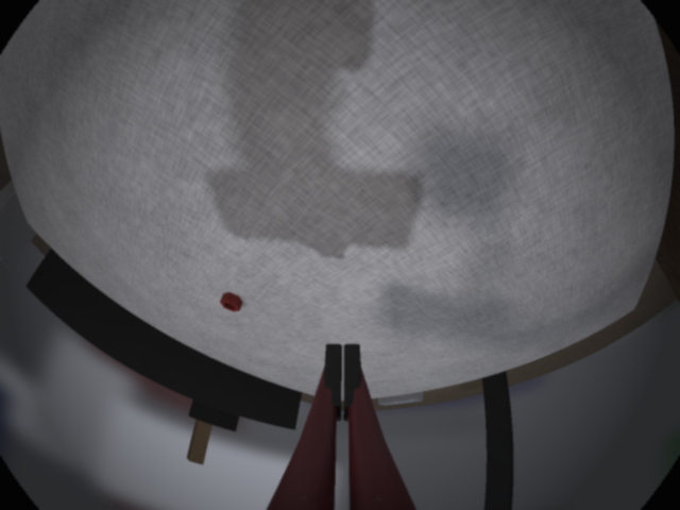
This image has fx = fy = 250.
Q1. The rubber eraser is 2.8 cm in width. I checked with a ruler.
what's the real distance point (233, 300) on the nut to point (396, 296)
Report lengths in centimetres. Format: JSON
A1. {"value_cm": 15.1}

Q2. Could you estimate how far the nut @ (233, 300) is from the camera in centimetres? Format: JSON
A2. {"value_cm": 21.7}

